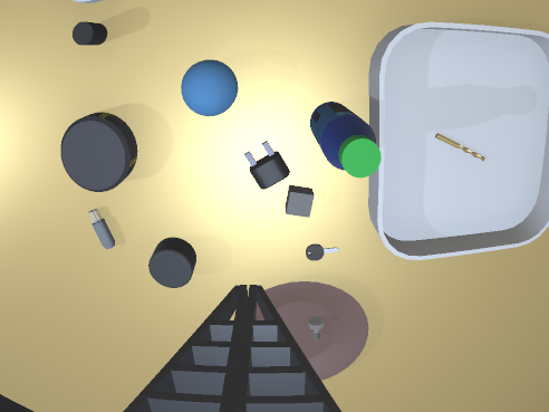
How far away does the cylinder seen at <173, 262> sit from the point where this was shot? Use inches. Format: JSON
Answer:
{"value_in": 18}
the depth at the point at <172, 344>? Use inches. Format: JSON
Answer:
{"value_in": 21}
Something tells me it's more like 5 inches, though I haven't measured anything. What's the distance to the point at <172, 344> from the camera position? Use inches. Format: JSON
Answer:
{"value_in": 21}
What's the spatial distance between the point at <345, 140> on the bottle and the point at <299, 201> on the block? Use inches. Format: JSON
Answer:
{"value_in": 6}
